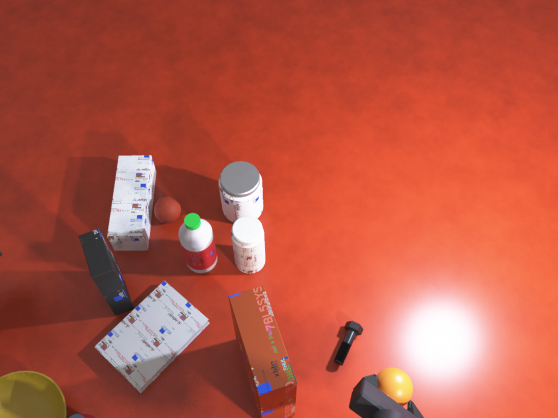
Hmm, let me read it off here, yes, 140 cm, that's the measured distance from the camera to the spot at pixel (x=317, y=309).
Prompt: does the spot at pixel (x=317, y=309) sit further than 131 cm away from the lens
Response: yes

